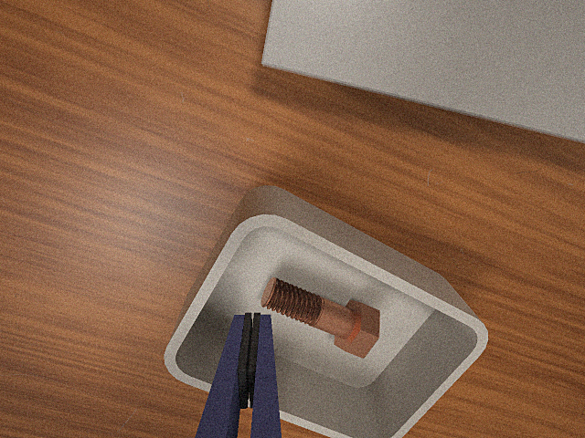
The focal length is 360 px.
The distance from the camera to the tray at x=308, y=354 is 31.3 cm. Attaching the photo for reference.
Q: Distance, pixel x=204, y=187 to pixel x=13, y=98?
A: 13 cm
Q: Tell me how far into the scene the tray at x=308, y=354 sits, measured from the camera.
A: 31.3 cm
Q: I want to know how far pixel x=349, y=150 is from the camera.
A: 25.1 cm
